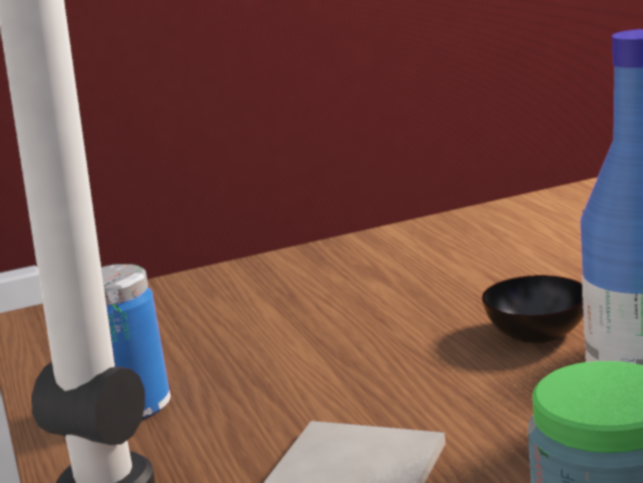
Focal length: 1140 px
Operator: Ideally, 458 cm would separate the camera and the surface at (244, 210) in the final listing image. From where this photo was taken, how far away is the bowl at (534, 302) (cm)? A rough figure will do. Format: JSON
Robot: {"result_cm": 104}
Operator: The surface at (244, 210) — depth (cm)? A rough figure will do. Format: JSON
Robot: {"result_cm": 372}
